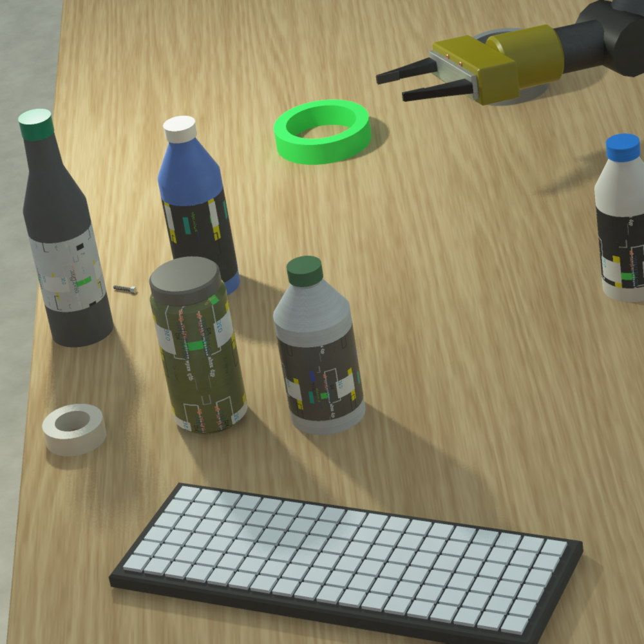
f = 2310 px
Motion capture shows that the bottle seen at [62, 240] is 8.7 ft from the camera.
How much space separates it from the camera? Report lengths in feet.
The depth is 8.7 ft.

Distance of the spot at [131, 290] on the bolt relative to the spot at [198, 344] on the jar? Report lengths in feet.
1.2 ft

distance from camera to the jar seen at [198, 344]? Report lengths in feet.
The depth is 8.1 ft.

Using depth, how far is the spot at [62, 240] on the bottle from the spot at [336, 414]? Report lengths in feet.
It comes to 1.3 ft.

